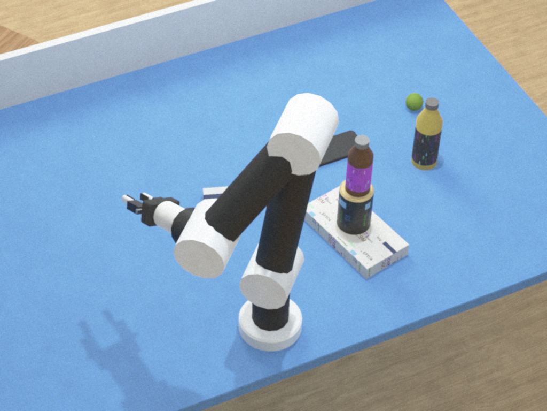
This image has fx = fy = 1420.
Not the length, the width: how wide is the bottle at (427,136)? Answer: 0.06 meters
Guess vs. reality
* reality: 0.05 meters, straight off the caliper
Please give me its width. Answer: 0.05 meters
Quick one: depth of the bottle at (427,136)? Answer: 2.67 meters
